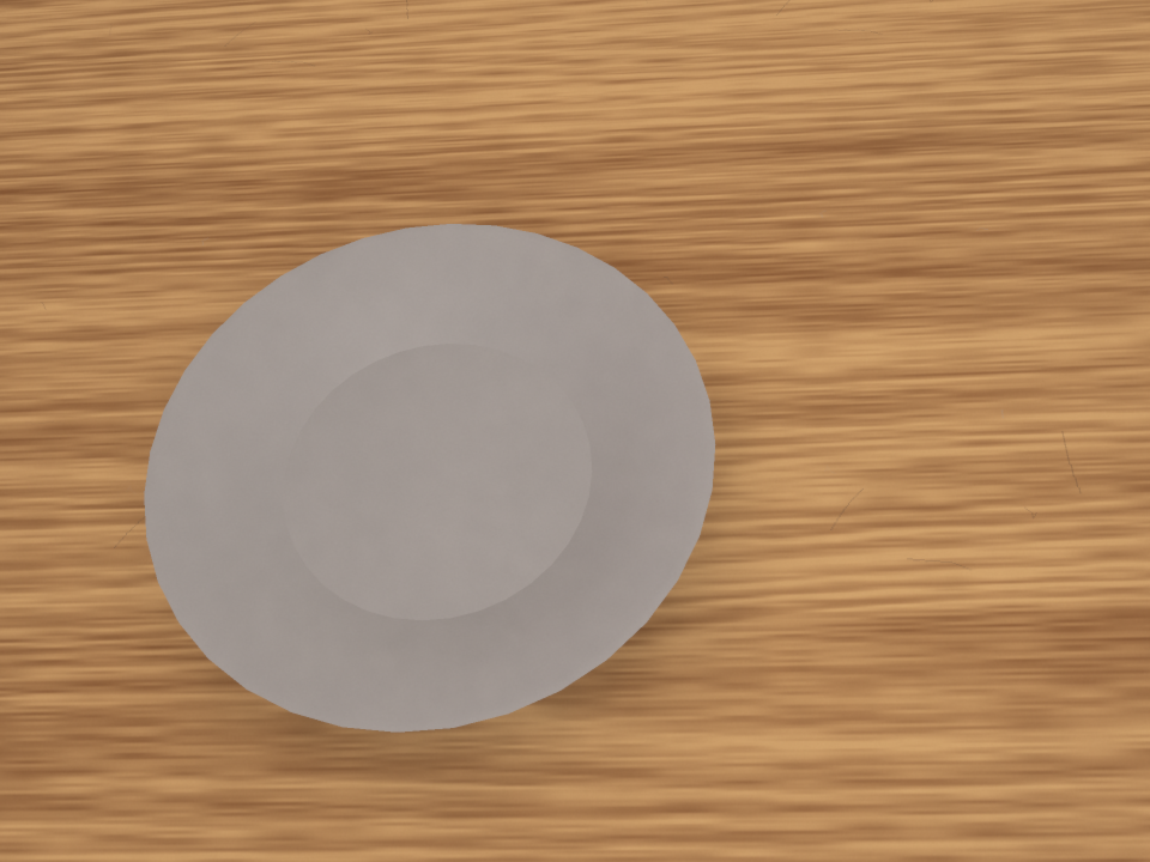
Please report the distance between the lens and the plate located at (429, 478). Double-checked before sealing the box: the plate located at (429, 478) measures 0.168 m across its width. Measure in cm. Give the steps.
Physical span ≈ 16.8 cm (from the question)
Opposite edges: (172, 606), (688, 348)
Span in pixels = √((688 − 172)² + (606 − 348)²) = 577 px
Focal length ≈ 1200 px
Distance from the camera = focal length × physical span / span in pixels = 1200 × 16.8 / 577 = 34.9 cm
